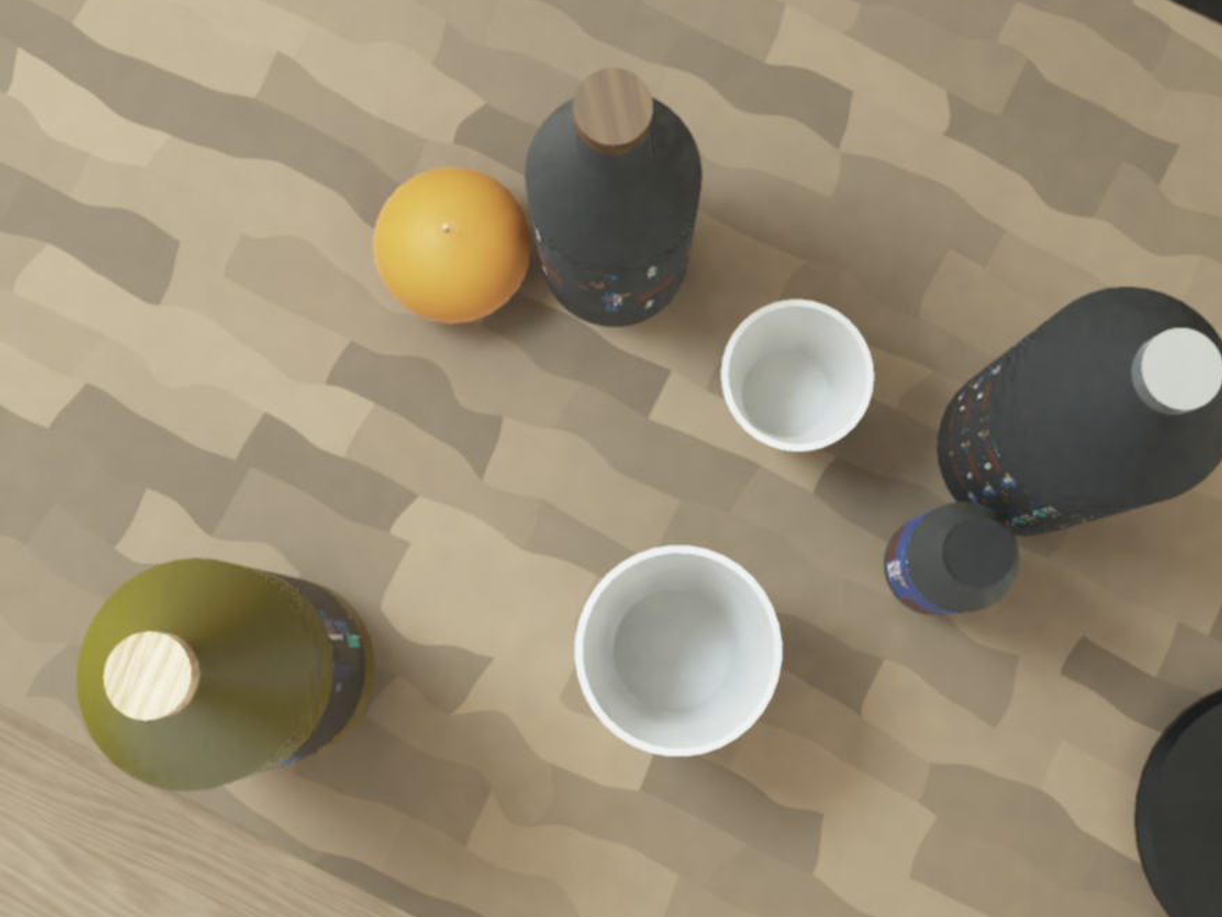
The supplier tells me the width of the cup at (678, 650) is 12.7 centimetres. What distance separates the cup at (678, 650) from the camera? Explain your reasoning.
True span ≈ 12.7 cm (your figure)
Opposite edges: (576, 650), (780, 650)
Span in pixels = 780 - 576 = 204 px
Focal length ≈ 2120 px
Depth = focal length · true span / span in pixels = 2120 · 12.7 / 204 = 132.0 cm
